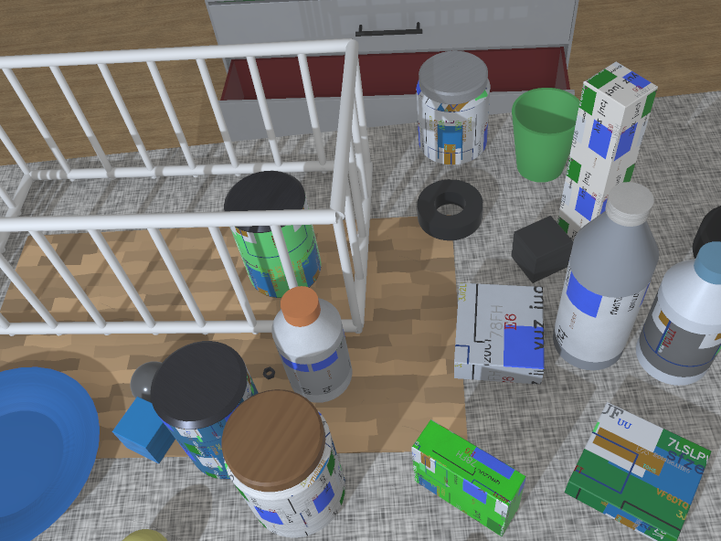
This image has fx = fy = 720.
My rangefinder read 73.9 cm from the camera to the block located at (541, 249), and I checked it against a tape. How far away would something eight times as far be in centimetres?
591.2 cm
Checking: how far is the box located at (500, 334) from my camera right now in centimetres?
roughly 69.8 cm
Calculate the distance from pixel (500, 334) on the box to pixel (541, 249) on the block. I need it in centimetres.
roughly 10.6 cm
